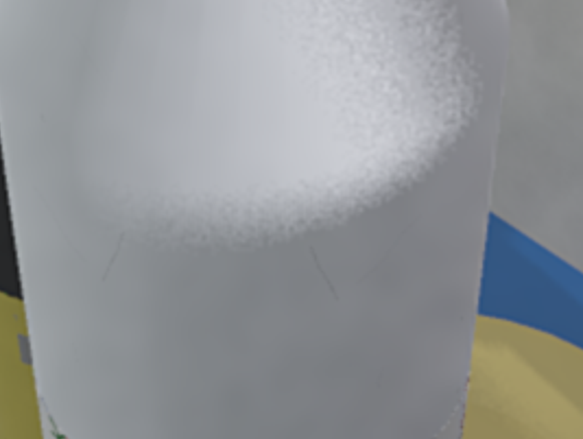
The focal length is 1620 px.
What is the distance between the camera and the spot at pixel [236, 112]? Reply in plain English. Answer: I'd say 0.241 metres.
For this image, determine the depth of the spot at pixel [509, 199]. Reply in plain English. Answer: About 1.181 metres from the camera.
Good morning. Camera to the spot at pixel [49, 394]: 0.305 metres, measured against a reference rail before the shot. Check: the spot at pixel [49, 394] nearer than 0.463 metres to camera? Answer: Yes
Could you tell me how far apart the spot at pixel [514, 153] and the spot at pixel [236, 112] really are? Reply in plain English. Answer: Straight line: 0.93 metres.
